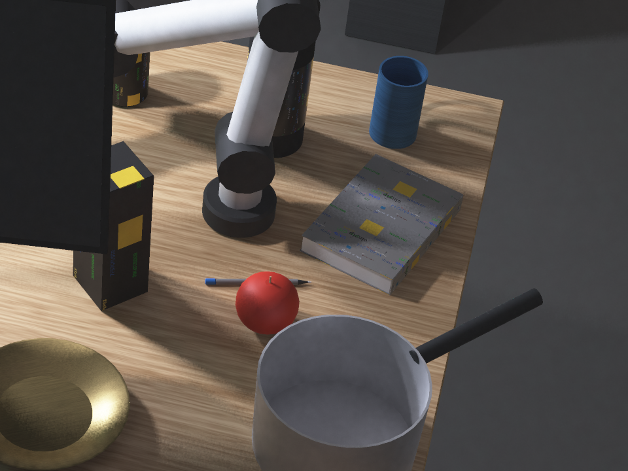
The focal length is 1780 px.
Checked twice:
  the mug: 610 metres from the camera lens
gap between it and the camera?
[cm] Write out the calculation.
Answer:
610 metres can't be right, so I'll go by the picture.
Physical span ≈ 12.8 cm
Edge pixels: (391, 147), (406, 56)
Apparent span = √((406 − 391)² + (147 − 56)²) = 92 px
Depth = focal length × physical span / apparent span = 1780 × 12.8 / 92 = 247.7 cm
